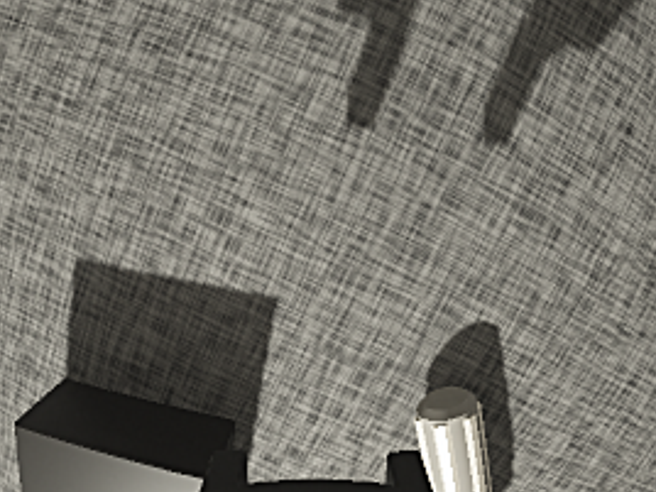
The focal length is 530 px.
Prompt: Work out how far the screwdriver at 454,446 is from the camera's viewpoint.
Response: 18 cm

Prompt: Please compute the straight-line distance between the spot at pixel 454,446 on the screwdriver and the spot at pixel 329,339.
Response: 6.3 cm

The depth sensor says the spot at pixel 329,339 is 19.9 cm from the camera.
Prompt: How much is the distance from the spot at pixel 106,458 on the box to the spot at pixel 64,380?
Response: 5.6 cm

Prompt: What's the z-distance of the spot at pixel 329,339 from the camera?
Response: 19.9 cm

